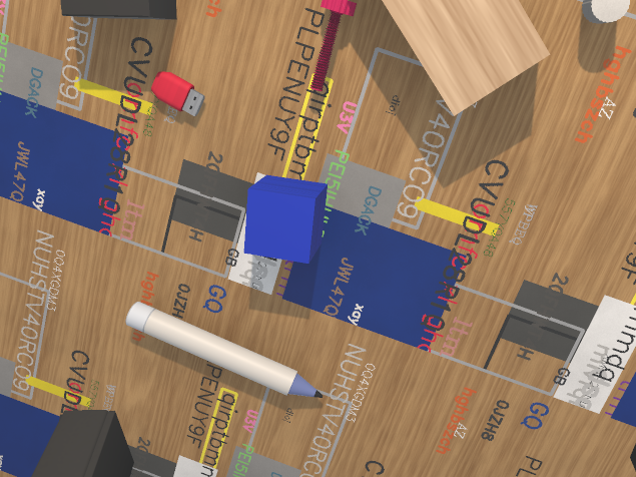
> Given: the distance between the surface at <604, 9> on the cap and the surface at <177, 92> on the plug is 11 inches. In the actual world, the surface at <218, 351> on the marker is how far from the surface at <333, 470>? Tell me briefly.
Straight line: 5.6 inches.
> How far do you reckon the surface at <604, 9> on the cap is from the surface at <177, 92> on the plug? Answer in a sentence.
The answer is 11 inches.
